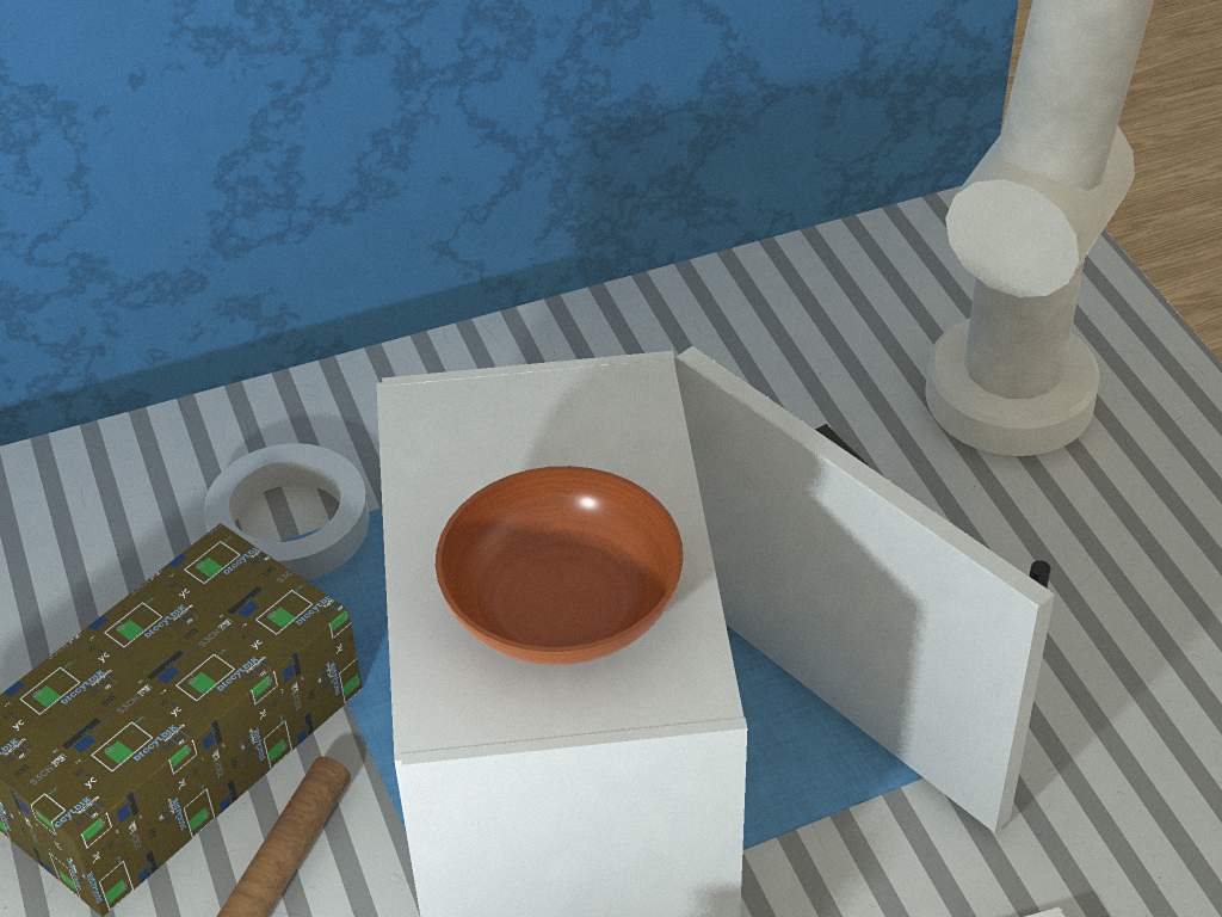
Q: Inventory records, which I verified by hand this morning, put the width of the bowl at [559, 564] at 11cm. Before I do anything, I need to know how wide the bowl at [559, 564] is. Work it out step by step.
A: Actual size ~ 11.0 cm (given)
There's nothing to calculate: the width is 11.0 cm.
